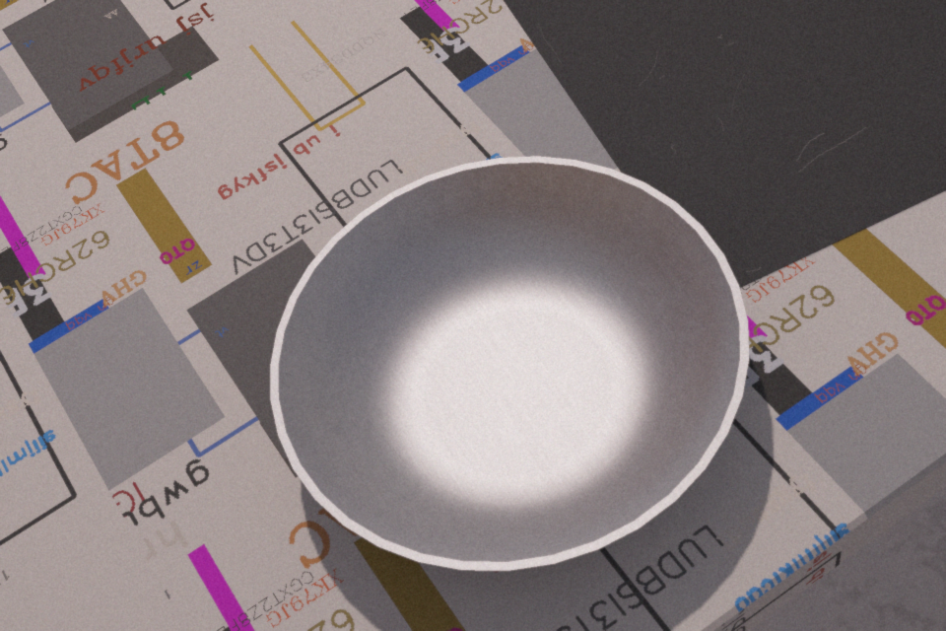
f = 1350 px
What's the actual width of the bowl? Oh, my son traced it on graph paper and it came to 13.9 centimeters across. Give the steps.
Actual span = 13.9 cm (as stated)
No estimate is needed, so the answer is 13.9 cm.
